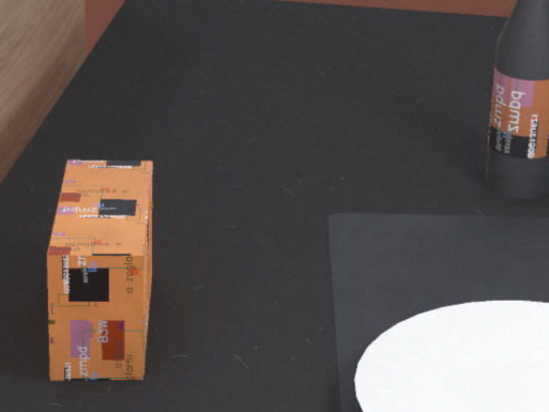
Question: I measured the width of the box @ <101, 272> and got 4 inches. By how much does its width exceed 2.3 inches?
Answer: Going by the figure you gave, it's 1.7 inches.

